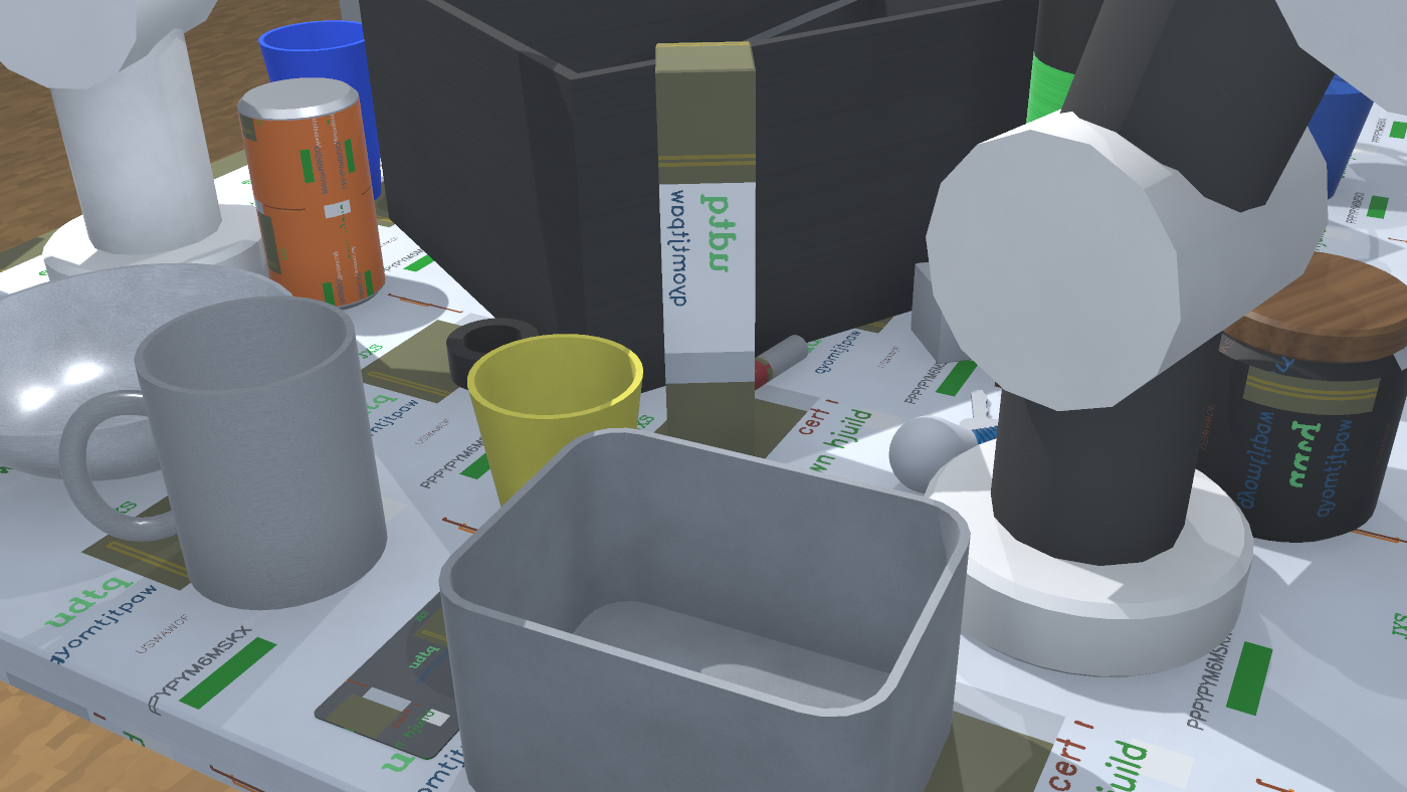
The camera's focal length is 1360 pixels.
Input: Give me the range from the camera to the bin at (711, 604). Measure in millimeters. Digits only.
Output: 536
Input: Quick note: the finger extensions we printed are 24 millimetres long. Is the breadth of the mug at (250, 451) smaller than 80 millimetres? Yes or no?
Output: no
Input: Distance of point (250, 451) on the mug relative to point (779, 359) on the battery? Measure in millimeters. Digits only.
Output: 289
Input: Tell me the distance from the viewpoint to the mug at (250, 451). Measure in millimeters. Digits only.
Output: 519
